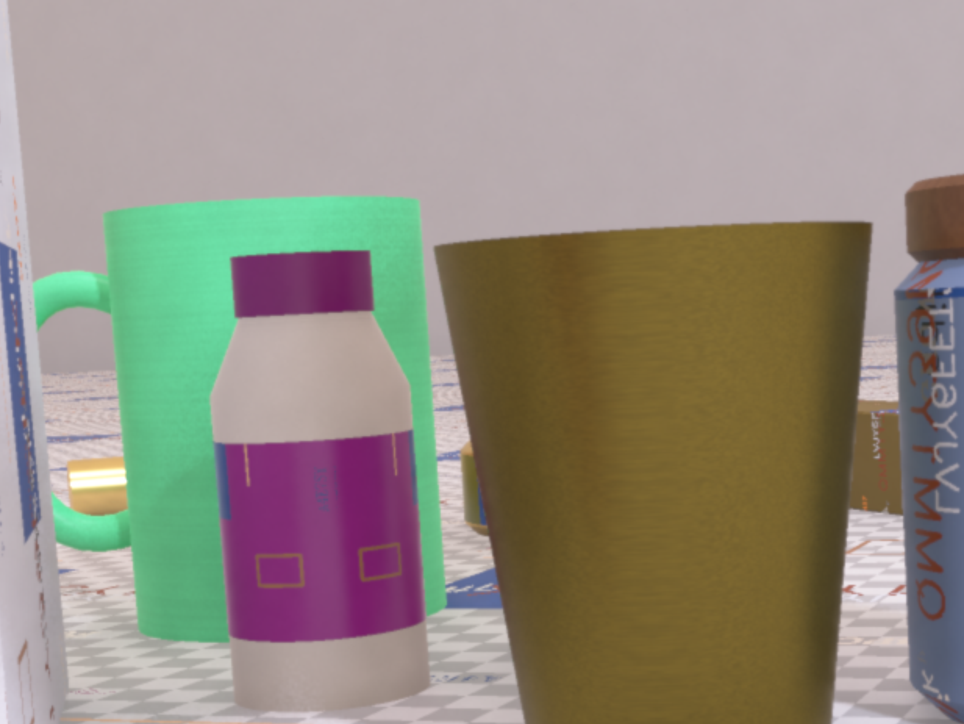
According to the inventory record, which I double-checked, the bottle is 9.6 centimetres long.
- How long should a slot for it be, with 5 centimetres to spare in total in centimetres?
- It works out to 14.6 centimetres.
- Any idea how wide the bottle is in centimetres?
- 4.2 centimetres wide.
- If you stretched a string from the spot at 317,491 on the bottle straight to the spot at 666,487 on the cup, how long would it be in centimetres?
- 11.4 centimetres
